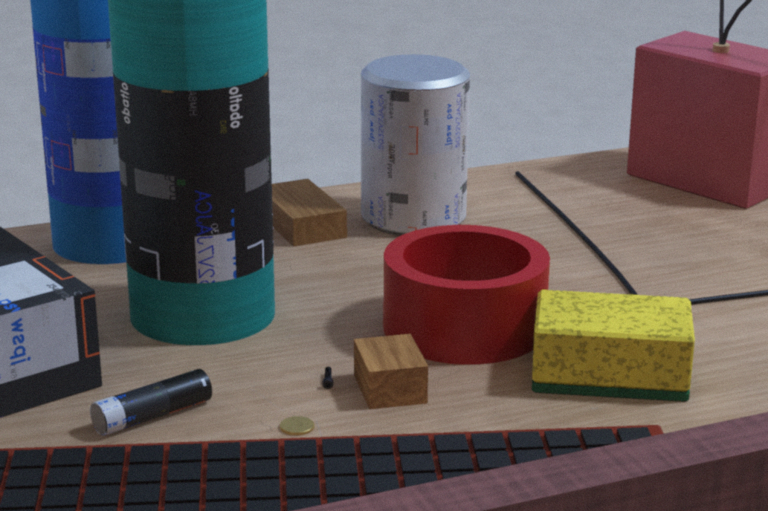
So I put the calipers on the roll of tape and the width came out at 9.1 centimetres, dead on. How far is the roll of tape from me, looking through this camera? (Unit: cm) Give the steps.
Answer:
Real size ≈ 9.1 cm, as given
Edge pixels: (383, 294), (537, 294)
Size in the image = 537 - 383 = 154 px
Focal length ≈ 1610 px
Depth = focal length · real size / size in the image = 1610 · 9.1 / 154 = 95.1 cm
